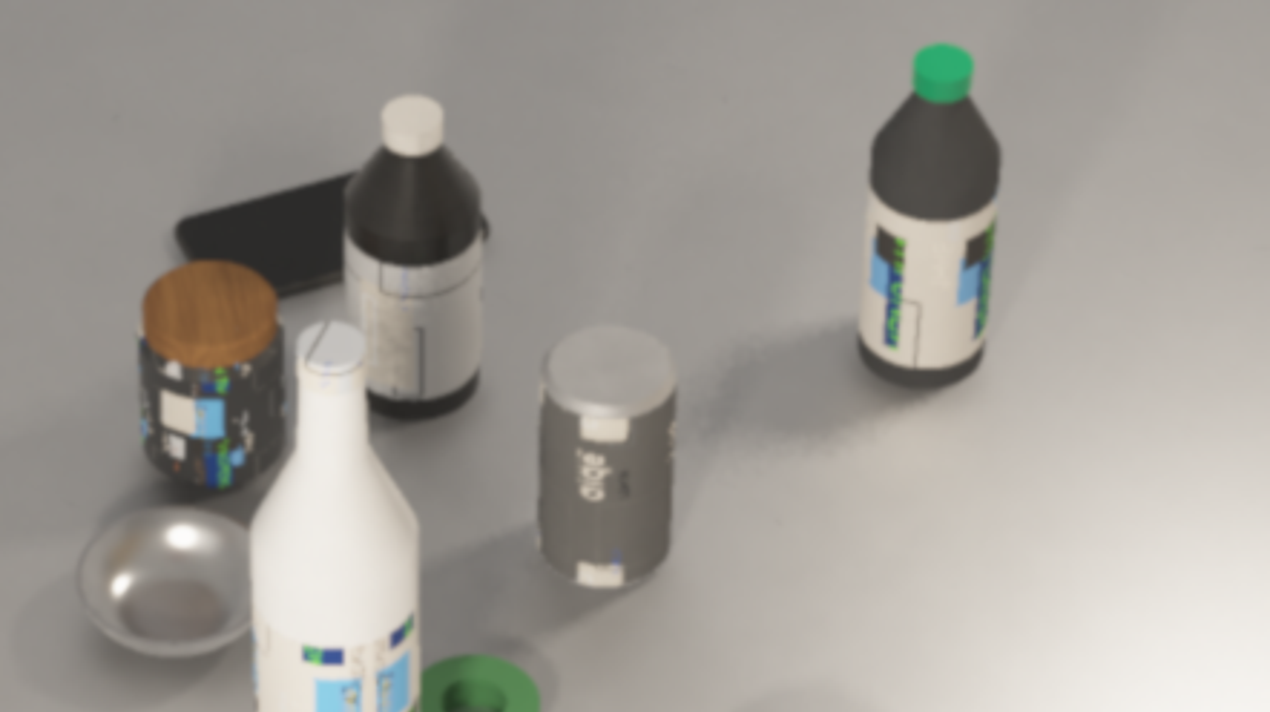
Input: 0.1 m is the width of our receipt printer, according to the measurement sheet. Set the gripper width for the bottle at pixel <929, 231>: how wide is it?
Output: Close to 0.06 m.
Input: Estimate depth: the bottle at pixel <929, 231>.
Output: That's 2.85 m.
